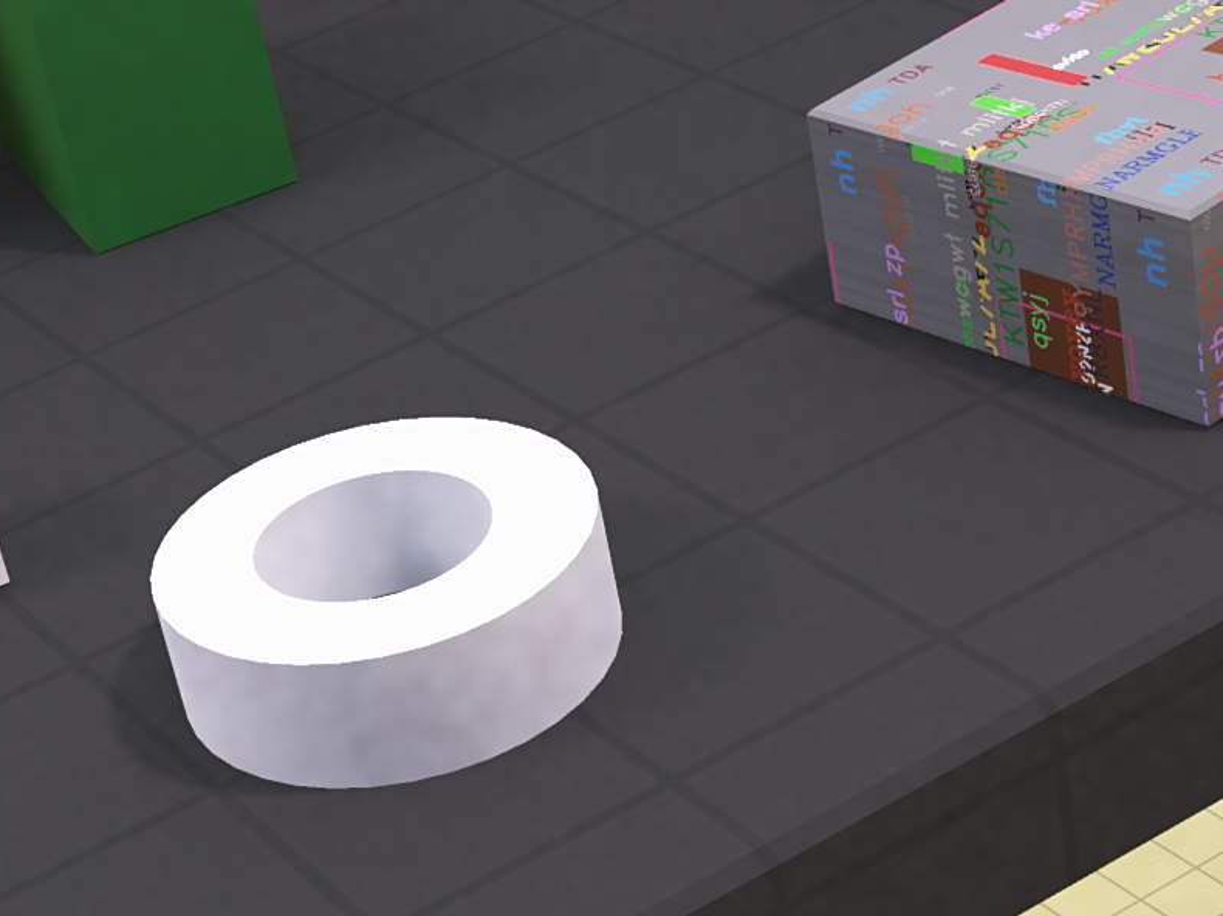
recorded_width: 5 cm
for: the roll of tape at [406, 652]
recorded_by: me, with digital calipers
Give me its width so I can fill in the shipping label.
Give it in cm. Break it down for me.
Actual size = 5.0 cm (given)
There's nothing to calculate: the width is 5.0 cm.
